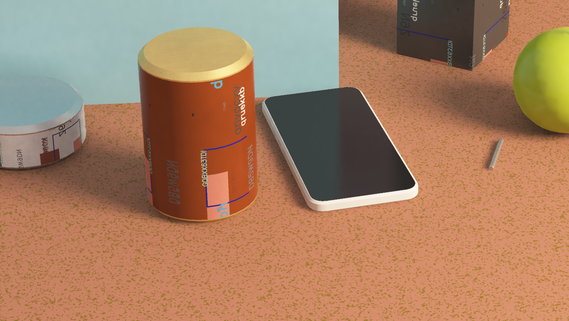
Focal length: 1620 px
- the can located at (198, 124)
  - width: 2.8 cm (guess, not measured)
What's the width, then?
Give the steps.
Distance from the camera ≈ 104.2 cm
Edges: (142, 127), (255, 122)
Apparent size = √((255 - 142)² + (127 - 122)²) = 113 px
Actual size = distance from the camera · apparent size / focal length = 104.2 · 113 / 1620 = 7.3 cm
